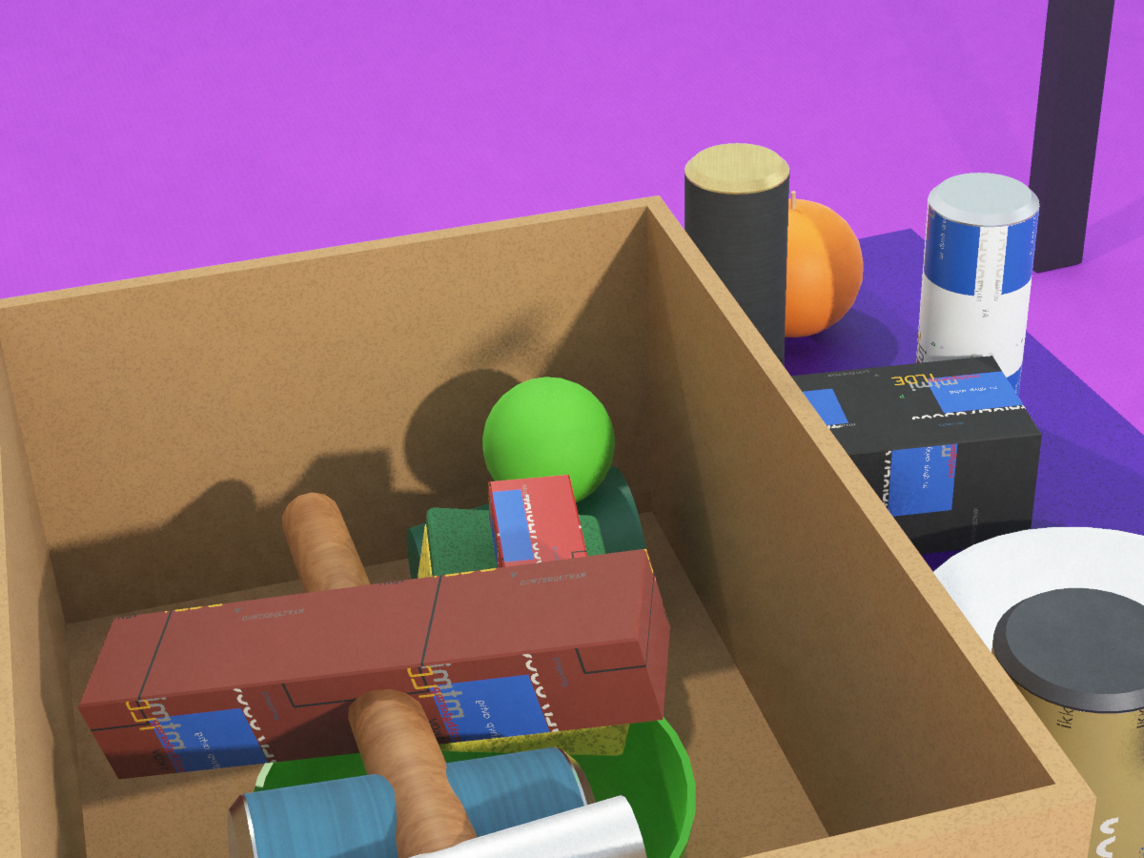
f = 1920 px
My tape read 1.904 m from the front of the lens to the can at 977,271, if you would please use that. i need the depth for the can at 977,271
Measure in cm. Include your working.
Distance from the camera: about 190.4 cm (as stated)
So the depth is 190.4 cm.
